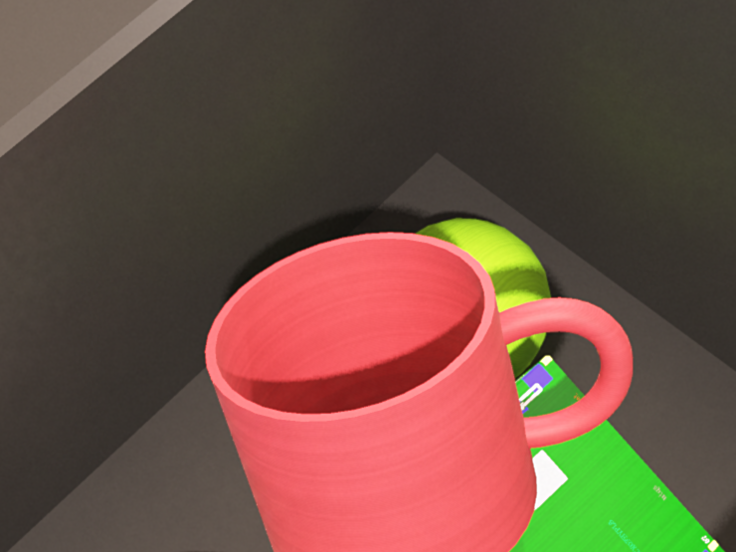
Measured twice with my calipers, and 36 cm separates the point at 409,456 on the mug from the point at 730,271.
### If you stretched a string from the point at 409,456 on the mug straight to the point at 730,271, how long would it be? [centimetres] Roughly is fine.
Straight line: 36 cm.

